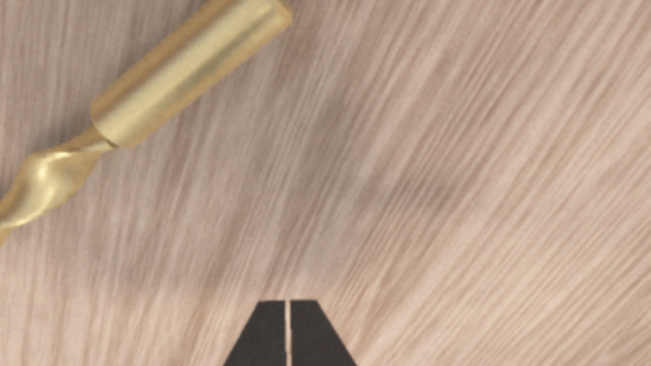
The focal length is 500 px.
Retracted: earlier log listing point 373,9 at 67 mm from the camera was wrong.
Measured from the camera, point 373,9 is 92 mm away.
